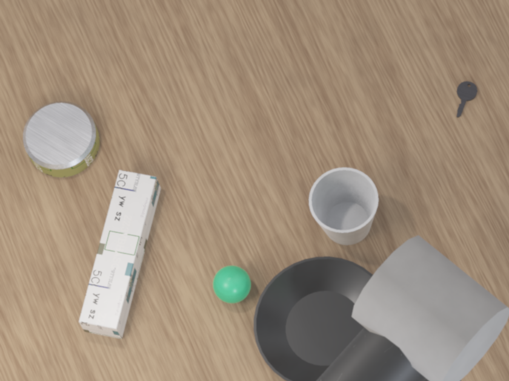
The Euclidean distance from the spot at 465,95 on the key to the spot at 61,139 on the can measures 0.47 m.
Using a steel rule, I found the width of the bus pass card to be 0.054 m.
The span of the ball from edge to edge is 0.04 m.
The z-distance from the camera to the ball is 2.49 m.
